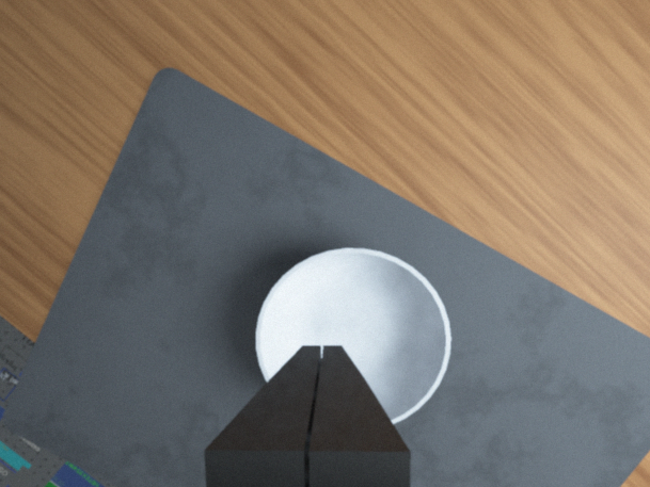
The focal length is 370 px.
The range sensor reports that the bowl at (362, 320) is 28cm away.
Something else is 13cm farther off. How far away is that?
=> That would be 41cm.
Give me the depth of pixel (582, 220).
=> The camera is 26.9cm from pixel (582, 220).
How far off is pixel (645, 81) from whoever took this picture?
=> That's 25.3cm.
